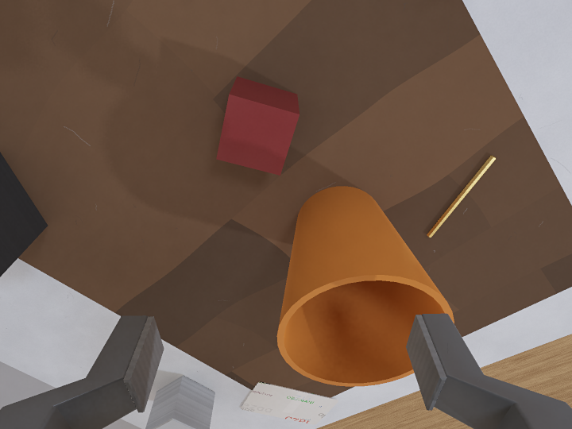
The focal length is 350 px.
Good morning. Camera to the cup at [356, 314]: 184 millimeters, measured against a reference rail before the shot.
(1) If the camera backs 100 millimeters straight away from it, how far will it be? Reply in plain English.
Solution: That would be 284 millimeters.
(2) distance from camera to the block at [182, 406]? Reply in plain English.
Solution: The distance between the lens and the block at [182, 406] is 276 millimeters.
